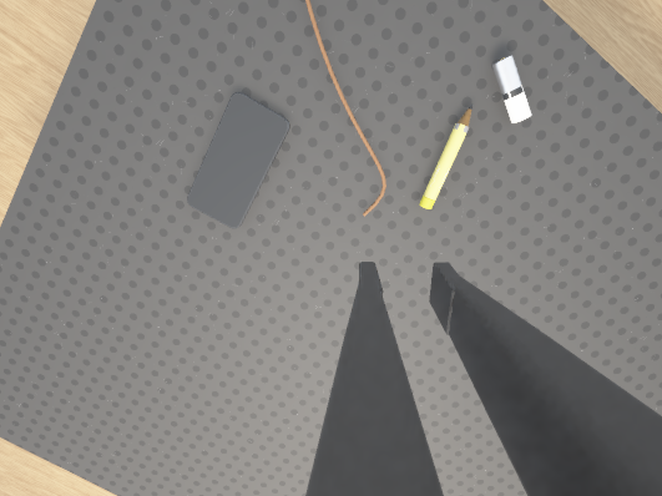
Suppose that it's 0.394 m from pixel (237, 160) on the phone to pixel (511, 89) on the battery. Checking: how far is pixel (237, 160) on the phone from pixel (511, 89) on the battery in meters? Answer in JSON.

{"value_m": 0.394}

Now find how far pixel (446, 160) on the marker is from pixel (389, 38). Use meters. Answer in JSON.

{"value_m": 0.184}

